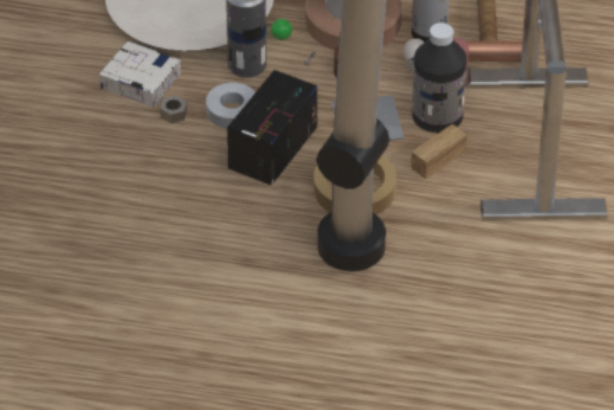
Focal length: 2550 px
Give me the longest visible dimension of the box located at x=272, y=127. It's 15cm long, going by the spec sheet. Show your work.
Actual size = 15.0 cm (as stated)
No estimate is needed, so the answer is 15.0 cm.
